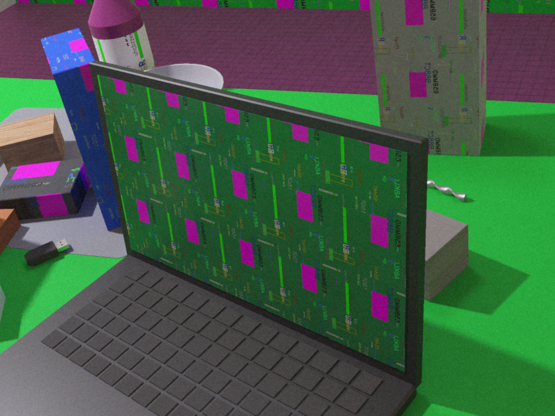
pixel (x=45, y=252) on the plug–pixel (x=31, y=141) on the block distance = 7.5 inches
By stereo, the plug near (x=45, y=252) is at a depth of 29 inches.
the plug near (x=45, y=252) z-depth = 29 inches
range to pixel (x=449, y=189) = 28.6 inches
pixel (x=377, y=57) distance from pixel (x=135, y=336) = 13.9 inches
